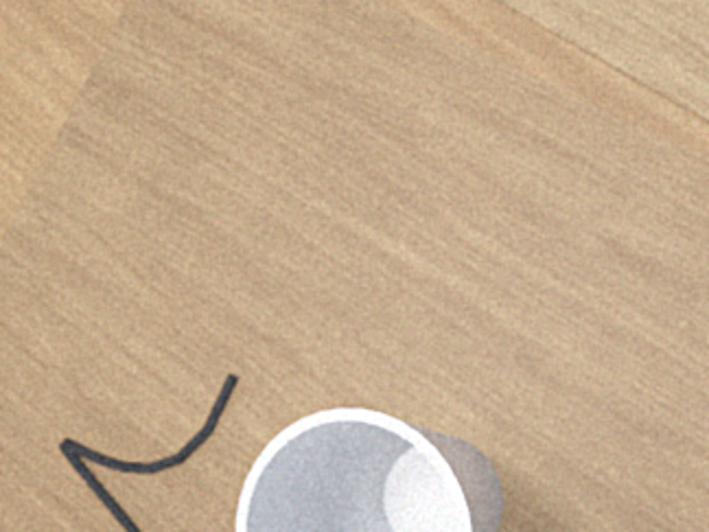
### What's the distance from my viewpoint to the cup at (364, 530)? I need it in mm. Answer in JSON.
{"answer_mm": 317}

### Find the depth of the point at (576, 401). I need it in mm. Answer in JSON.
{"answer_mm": 316}

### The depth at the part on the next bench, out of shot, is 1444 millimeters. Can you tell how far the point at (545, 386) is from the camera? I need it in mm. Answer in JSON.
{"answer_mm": 322}

